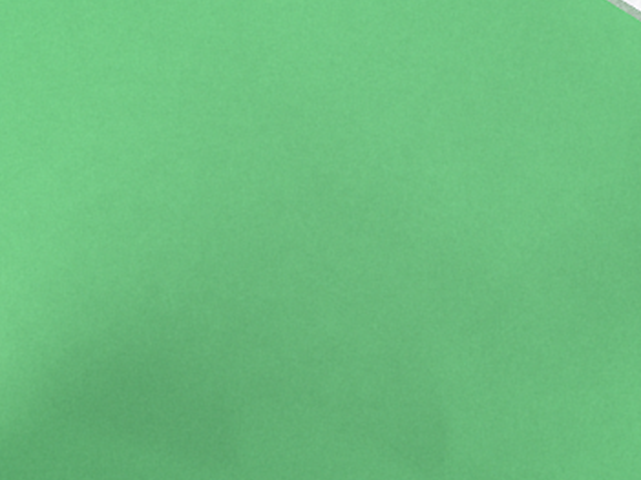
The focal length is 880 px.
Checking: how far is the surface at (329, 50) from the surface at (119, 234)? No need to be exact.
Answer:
4 cm.
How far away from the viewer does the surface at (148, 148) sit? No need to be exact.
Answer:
14 cm.
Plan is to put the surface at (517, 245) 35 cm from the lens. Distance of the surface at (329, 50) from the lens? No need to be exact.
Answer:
13 cm.
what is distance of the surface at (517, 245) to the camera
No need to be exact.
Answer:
13 cm.
